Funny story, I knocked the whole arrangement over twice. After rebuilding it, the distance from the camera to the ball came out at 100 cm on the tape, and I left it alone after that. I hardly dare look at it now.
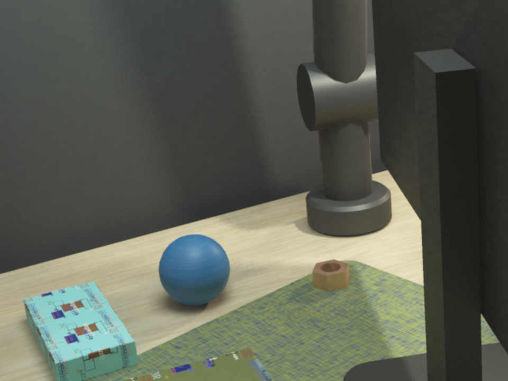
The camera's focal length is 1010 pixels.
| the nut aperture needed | 4 cm |
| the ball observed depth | 100 cm |
